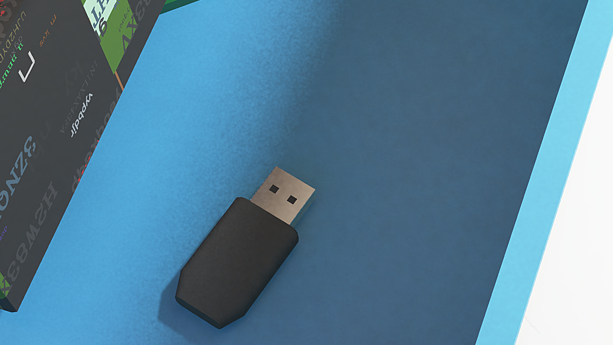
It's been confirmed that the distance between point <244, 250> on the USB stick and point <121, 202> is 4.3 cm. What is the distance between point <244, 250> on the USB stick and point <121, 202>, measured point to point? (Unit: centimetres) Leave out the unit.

4.3

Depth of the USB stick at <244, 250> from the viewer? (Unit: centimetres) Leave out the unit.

41.4

